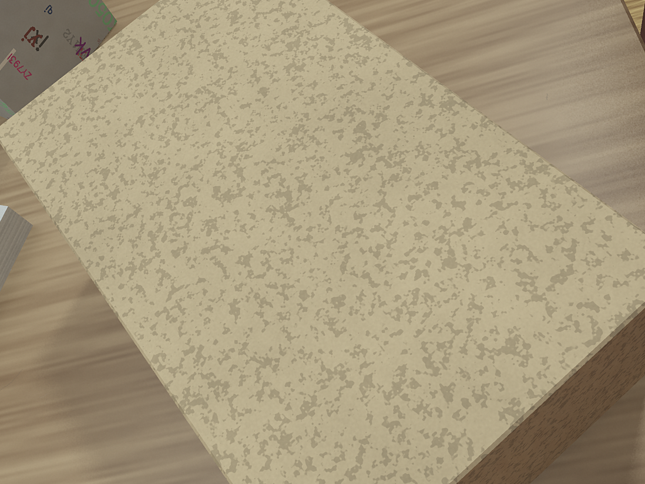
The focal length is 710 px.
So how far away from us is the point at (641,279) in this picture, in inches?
6.1 in
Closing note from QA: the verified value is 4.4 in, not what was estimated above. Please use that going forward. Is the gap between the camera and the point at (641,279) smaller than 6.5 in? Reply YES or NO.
YES
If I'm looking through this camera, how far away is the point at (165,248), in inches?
5.5 in
